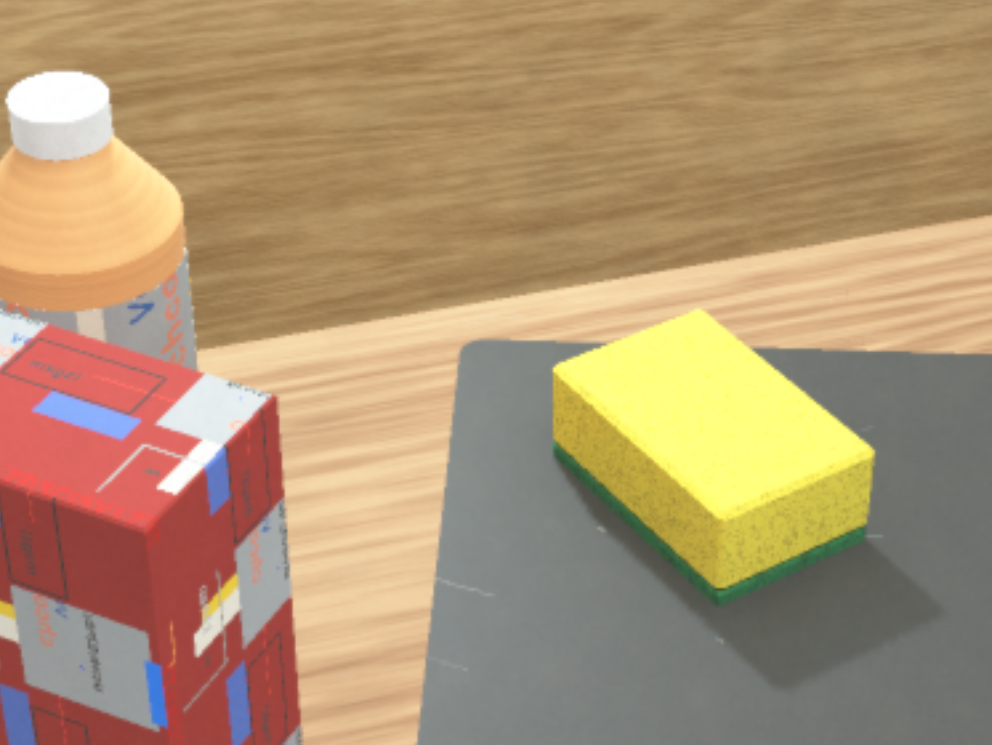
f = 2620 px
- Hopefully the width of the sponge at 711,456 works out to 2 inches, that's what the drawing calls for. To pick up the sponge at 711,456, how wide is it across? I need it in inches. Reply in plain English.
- The span of the sponge at 711,456 from edge to edge is 2.7 inches.
